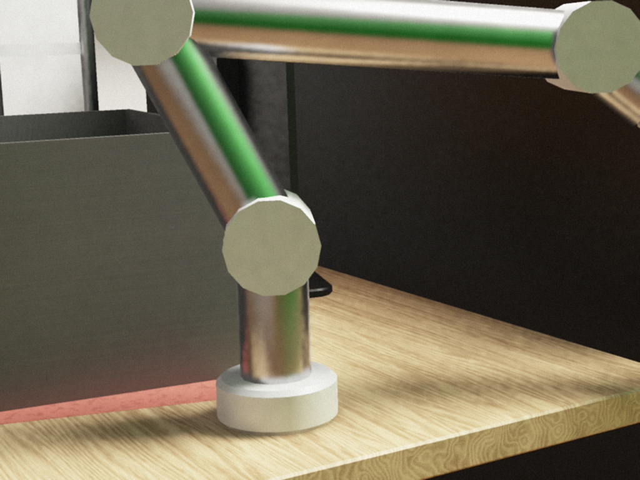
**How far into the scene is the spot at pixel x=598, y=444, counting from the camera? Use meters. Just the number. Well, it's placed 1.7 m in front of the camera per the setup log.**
1.7

